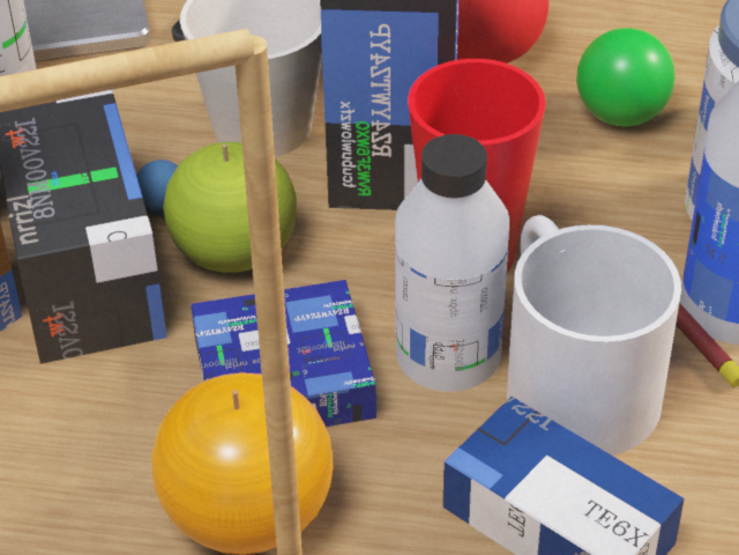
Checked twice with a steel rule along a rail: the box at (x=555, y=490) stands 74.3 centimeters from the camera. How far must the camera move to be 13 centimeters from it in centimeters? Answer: 61.3 centimeters
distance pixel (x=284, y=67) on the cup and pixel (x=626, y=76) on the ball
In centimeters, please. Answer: 19.3 centimeters
